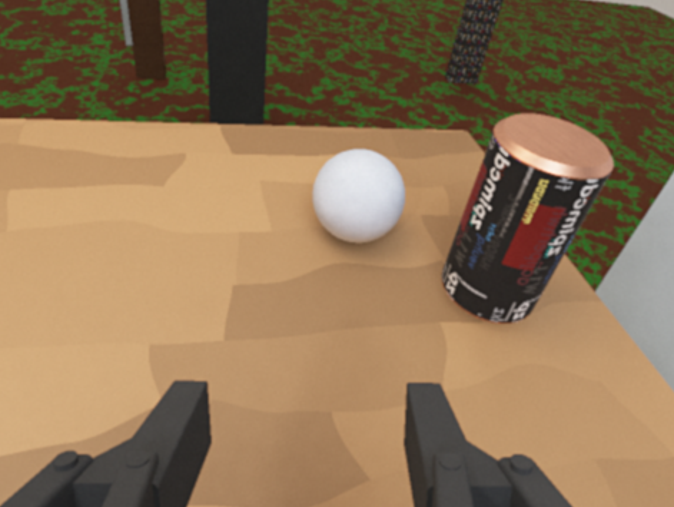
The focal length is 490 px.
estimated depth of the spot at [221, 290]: 12.4 inches
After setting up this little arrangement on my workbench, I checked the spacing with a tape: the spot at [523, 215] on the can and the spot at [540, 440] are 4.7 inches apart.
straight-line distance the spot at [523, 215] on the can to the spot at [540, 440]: 4.7 inches
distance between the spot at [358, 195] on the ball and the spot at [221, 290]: 4.2 inches
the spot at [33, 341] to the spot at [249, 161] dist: 8.6 inches
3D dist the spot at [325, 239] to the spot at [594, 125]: 102.3 inches
